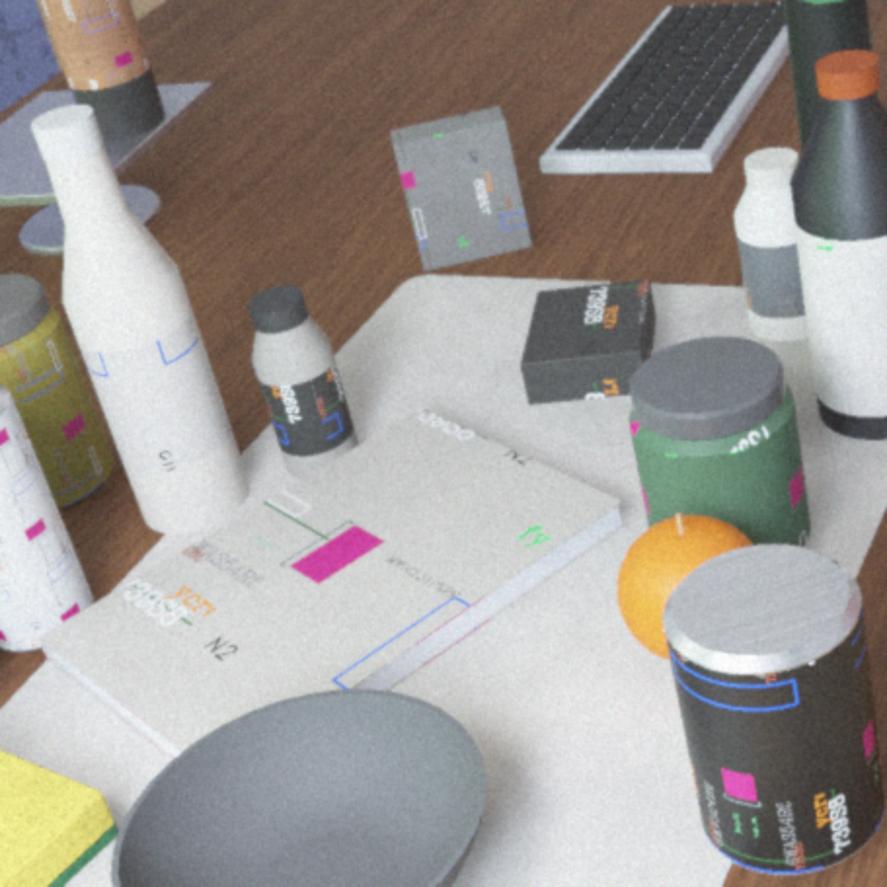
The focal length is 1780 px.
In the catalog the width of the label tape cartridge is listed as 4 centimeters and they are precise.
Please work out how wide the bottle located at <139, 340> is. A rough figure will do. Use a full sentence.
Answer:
Edge to edge, the bottle located at <139, 340> spans 6 centimeters.
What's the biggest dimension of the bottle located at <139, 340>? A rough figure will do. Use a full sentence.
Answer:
The longest visible dimension of the bottle located at <139, 340> is 23 centimeters.
